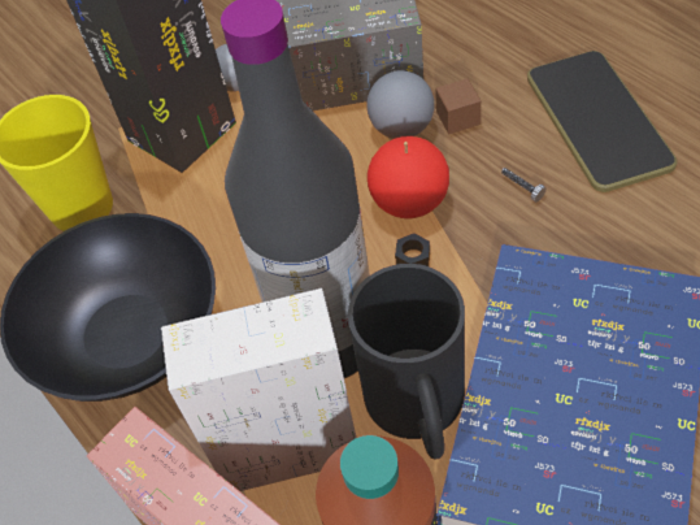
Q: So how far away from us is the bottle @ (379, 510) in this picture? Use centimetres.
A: Close to 48 centimetres.
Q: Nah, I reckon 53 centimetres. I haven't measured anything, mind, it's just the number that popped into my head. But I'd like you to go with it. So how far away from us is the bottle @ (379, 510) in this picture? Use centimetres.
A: It's about 48 centimetres away.
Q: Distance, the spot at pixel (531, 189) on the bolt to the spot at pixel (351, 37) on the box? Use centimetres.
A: Around 19.3 centimetres.
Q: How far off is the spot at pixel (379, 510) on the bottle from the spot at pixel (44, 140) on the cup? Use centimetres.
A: Around 44.3 centimetres, point to point.
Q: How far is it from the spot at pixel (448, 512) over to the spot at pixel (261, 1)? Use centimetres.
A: Roughly 32.7 centimetres in a straight line.
